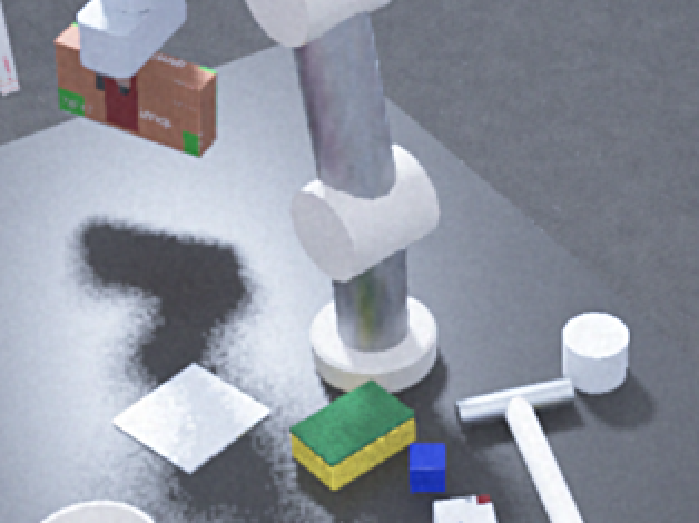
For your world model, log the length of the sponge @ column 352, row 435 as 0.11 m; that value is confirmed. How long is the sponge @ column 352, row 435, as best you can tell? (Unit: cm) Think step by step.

Actual size = 11.0 cm (your figure)
There's nothing to calculate: the length is 11.0 cm.
